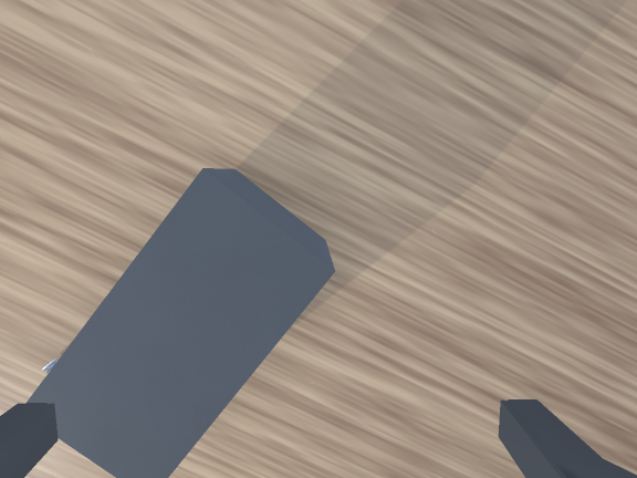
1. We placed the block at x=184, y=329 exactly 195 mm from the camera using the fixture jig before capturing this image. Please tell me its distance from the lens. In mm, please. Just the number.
195
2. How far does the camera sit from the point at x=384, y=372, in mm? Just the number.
293
